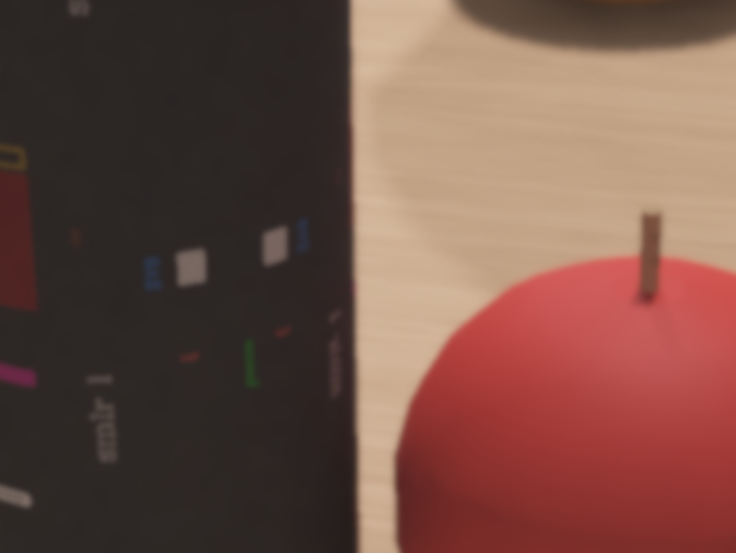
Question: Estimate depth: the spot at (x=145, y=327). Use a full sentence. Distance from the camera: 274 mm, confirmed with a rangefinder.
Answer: The camera is separated from the spot at (x=145, y=327) by 274 mm.

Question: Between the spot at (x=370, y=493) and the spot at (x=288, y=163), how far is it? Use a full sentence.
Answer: Measured point to point, the spot at (x=288, y=163) and the spot at (x=370, y=493) are 98 mm apart.

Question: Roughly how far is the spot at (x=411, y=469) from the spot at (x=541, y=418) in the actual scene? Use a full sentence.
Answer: Measured point to point, the spot at (x=411, y=469) and the spot at (x=541, y=418) are 21 mm apart.

